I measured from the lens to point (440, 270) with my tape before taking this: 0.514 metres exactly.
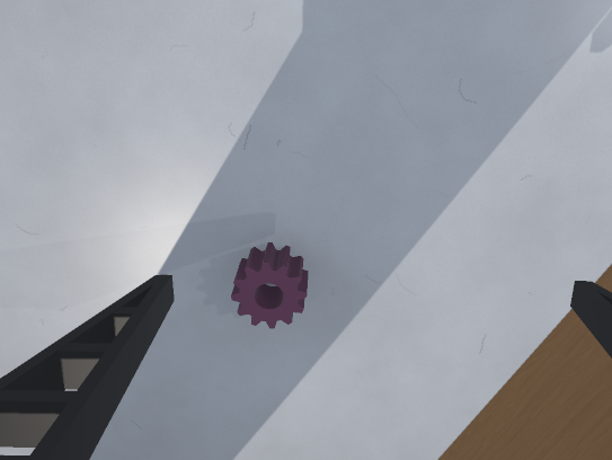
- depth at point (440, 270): 0.514 metres
